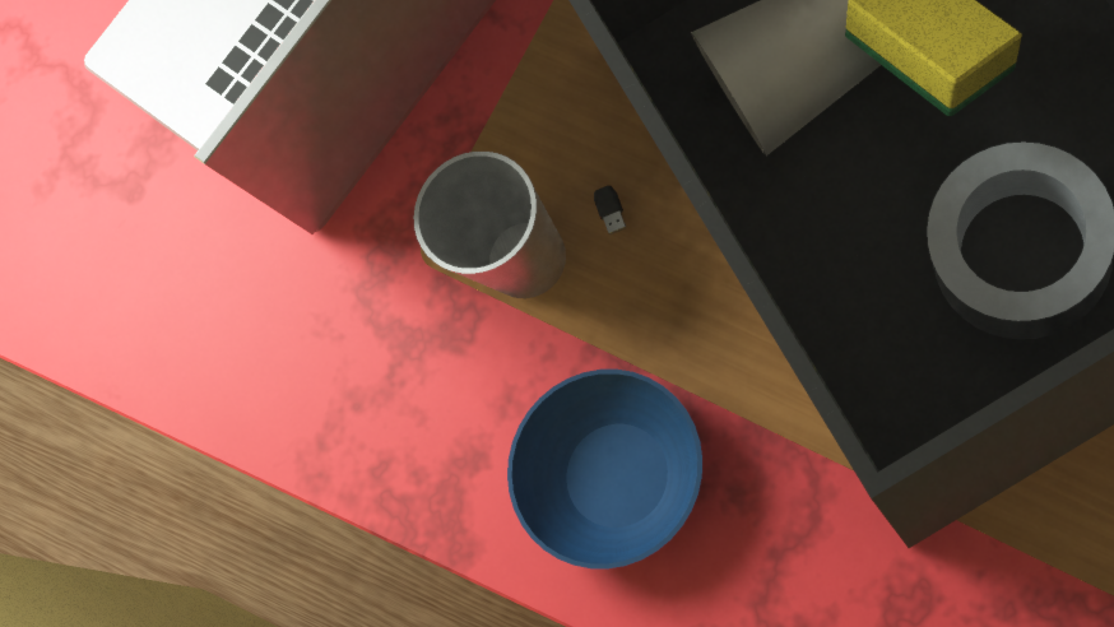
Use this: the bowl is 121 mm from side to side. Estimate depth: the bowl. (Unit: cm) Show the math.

Physical span ~ 12.1 cm, as given
Opposite edges: (507, 468), (701, 468)
Apparent span = 701 - 507 = 194 px
Focal length ~ 1660 px
Depth = focal length * physical span / apparent span = 1660 * 12.1 / 194 = 103.5 cm
